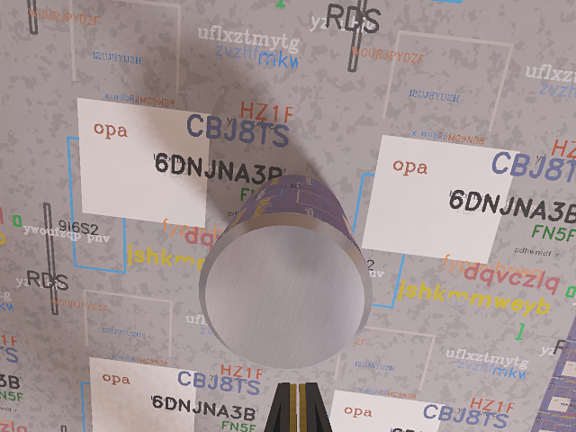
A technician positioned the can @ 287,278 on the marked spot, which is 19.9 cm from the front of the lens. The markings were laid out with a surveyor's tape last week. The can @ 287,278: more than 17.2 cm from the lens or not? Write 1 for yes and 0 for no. 1
